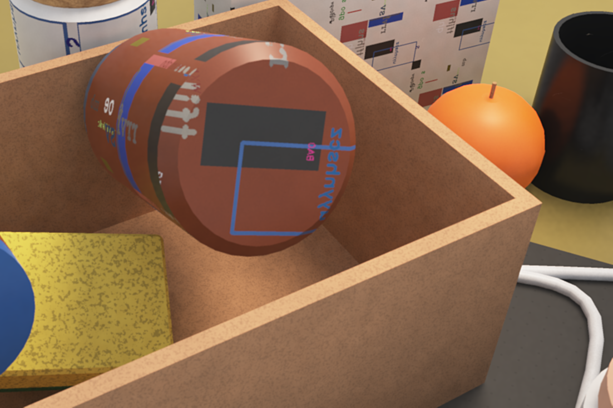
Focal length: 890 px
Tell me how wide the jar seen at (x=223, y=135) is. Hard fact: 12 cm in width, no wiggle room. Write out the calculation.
Actual size ≈ 12.0 cm (from the question)
Answer: 12.0 cm
